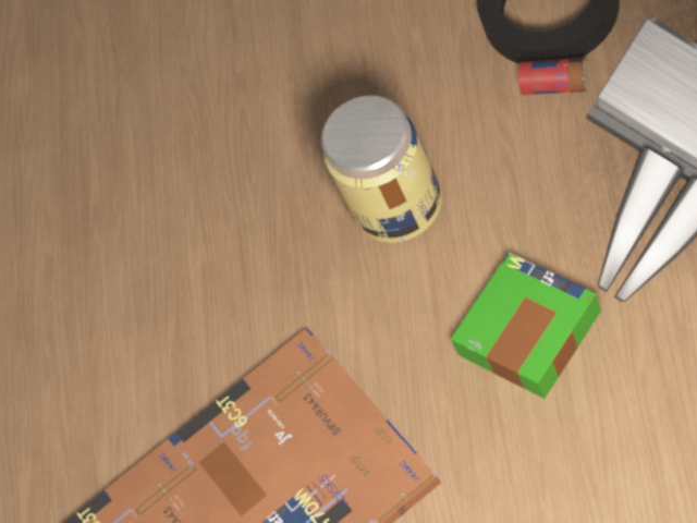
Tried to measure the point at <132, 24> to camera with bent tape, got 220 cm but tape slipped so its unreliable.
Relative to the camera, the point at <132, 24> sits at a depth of 166.3 cm.
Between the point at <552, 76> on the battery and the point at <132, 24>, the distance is 38.2 cm.
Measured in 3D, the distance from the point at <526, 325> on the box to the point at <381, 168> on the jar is 15.3 cm.
